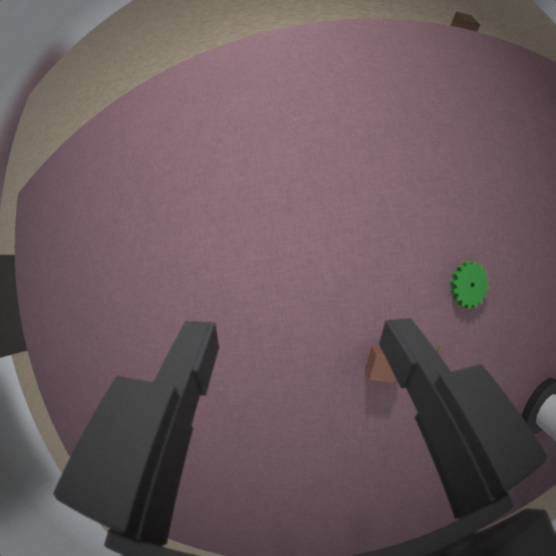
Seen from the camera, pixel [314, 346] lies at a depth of 24.1 centimetres.
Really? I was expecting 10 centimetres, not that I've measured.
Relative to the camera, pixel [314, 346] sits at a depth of 24.1 centimetres.
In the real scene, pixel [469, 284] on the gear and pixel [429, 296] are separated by 4.7 centimetres, point to point.
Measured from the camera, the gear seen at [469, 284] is 19.7 centimetres away.
